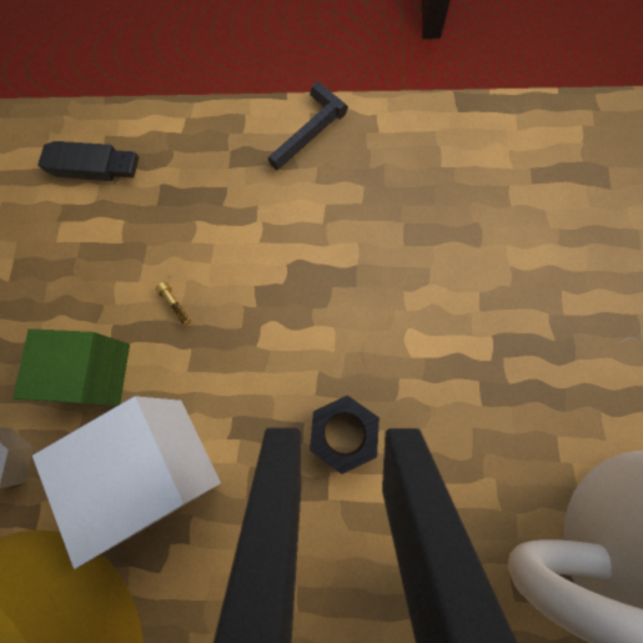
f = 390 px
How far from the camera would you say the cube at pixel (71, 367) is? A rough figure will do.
15 cm.
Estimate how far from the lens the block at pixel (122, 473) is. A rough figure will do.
13 cm.
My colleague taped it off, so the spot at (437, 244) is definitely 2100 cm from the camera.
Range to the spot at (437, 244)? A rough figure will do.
It looks closer to 18 cm, so I'd double-check that 2100 cm.
